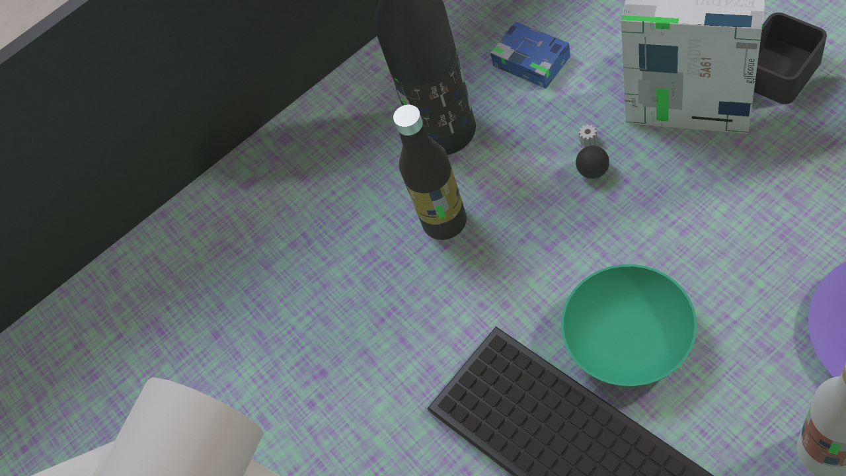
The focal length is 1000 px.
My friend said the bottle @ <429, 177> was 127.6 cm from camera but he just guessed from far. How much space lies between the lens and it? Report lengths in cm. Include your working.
True size ≈ 5.7 cm
Opposite edges: (404, 179), (450, 164)
Apparent size = √((450 − 404)² + (179 − 164)²) = 48 px
Distance = focal length × true size / apparent size = 1000 × 5.7 / 48 = 118.8 cm
